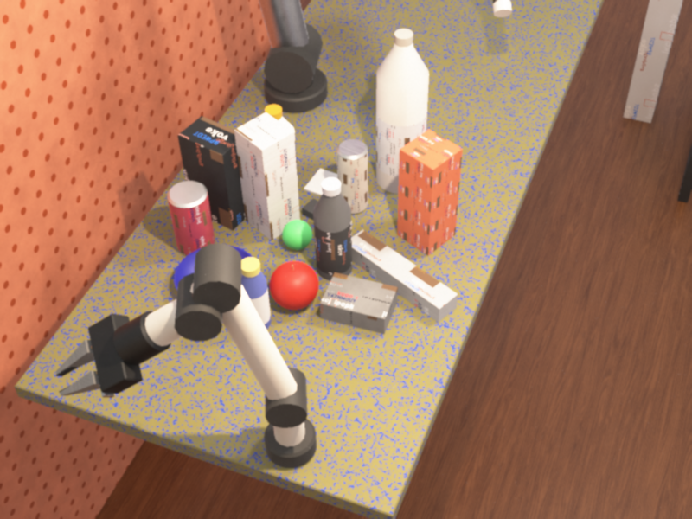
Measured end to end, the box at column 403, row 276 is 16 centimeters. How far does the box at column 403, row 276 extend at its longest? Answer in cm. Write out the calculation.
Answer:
Physical size ≈ 16.0 cm (given)
No estimate is needed, so the answer is 16.0 cm.
